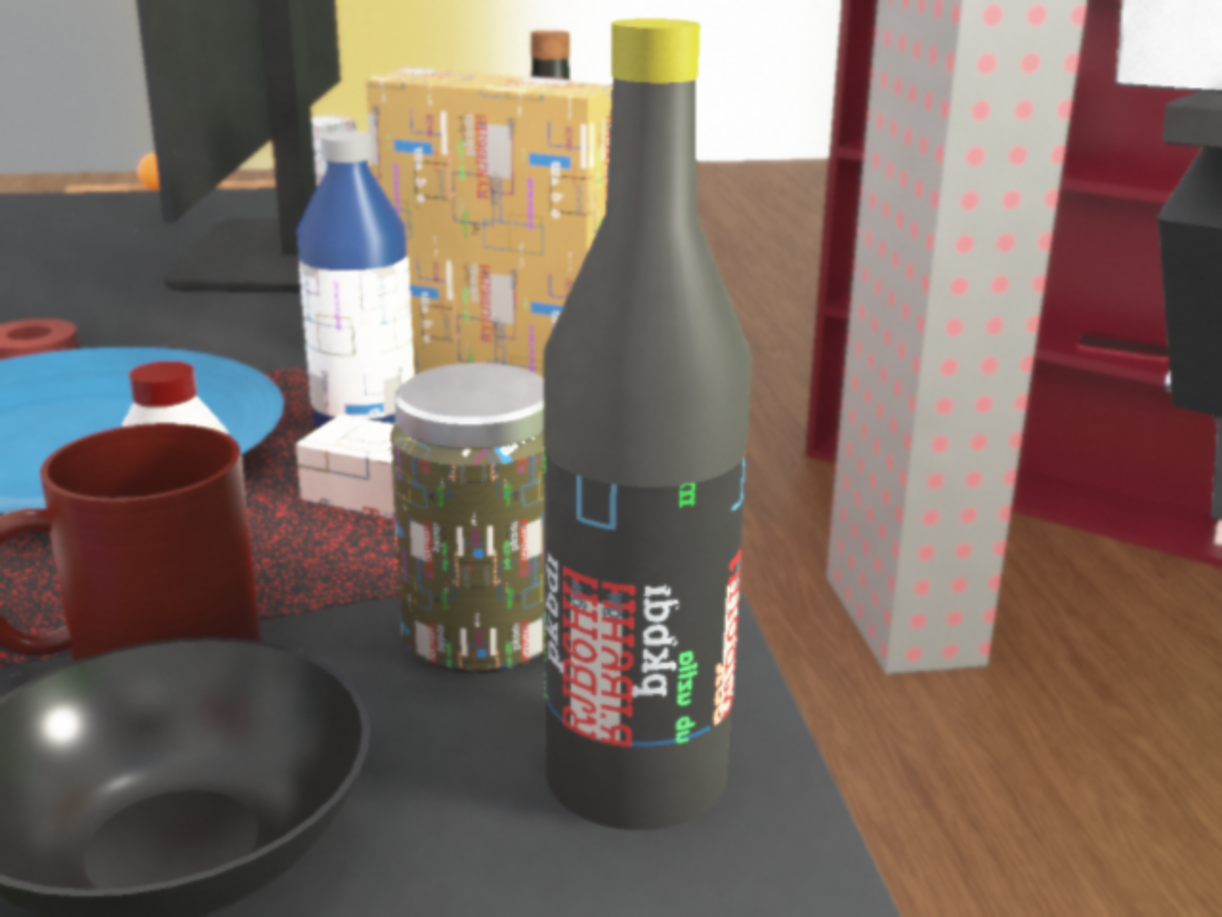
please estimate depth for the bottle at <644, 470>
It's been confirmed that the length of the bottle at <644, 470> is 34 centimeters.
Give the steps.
Physical span = 34.0 cm (given)
Endpoints: (647, 18), (647, 830)
Span in pixels = 830 - 18 = 812 px
Focal length: about 1360 px
Depth = focal length * physical span / span in pixels = 1360 * 34.0 / 812 = 56.9 cm
